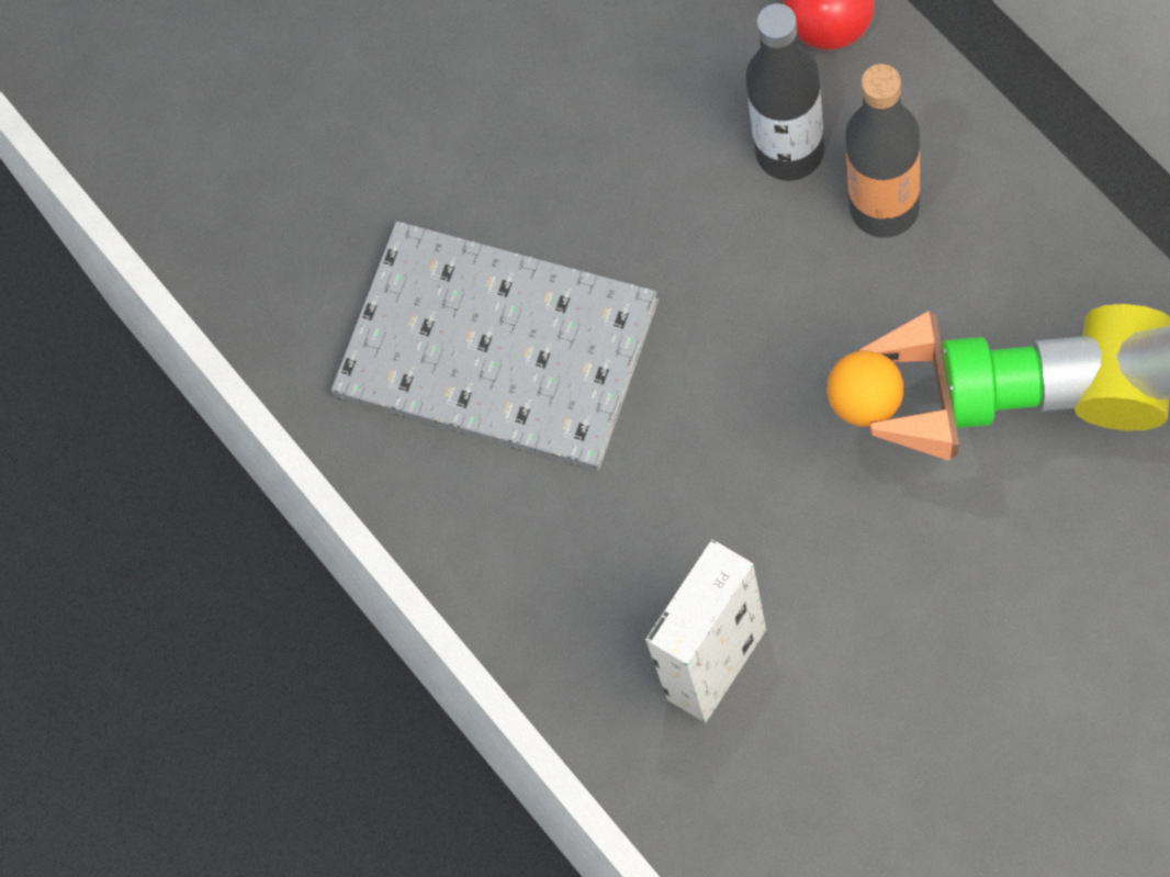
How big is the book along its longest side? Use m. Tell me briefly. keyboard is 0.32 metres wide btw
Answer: The longest visible dimension of the book is 0.24 metres.
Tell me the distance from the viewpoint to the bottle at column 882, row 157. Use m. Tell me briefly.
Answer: The range from the camera to the bottle at column 882, row 157 is 2.15 metres.
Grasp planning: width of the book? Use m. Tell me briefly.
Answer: The width across the book works out to 0.17 metres.
